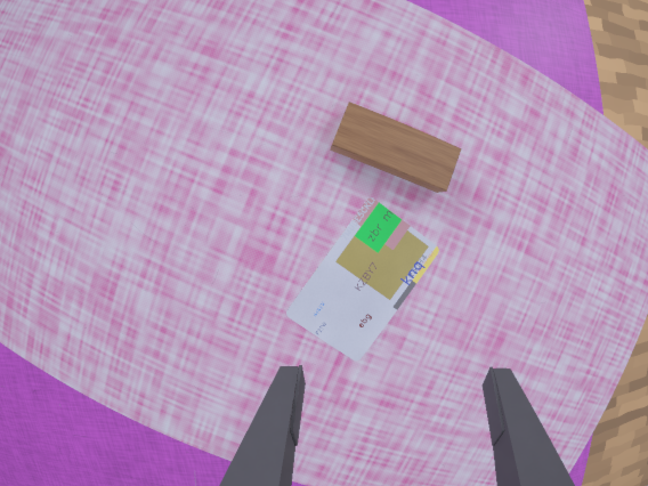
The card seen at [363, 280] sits 238mm from the camera.
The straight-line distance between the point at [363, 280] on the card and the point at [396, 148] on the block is 78mm.
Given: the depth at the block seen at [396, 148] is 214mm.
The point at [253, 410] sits 243mm from the camera.
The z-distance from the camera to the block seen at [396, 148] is 214mm.
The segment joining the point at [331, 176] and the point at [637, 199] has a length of 232mm.
